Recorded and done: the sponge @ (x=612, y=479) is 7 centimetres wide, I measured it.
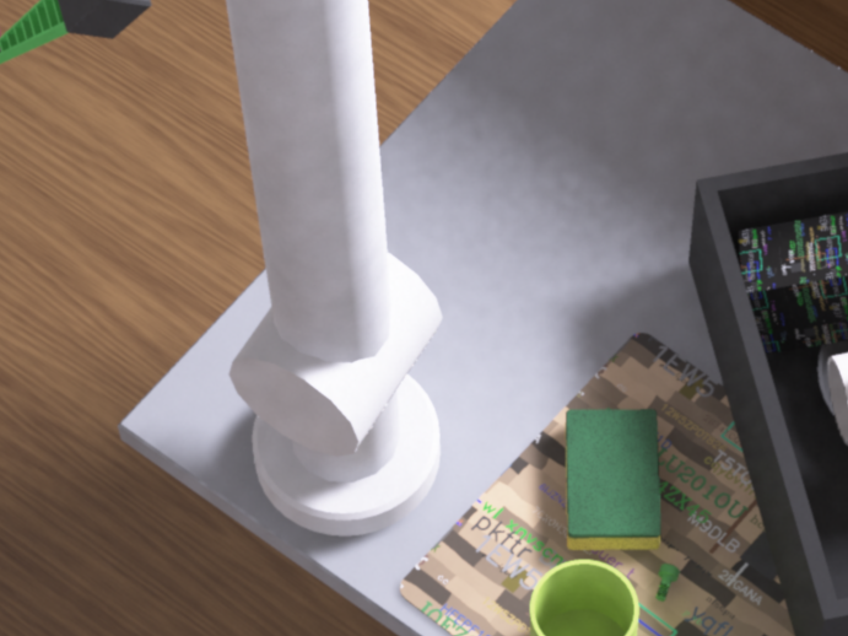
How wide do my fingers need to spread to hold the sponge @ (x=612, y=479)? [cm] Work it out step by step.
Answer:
Physical size: about 7.0 cm (your figure)
So the width is 7.0 cm.
